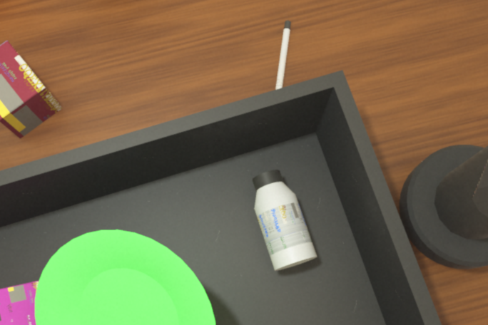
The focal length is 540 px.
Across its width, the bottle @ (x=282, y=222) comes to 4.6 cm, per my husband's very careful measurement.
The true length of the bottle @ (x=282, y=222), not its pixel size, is 10.5 cm.
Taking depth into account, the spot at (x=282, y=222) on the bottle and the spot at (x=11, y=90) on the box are 32.3 cm apart.
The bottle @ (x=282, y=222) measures 4.6 cm across.
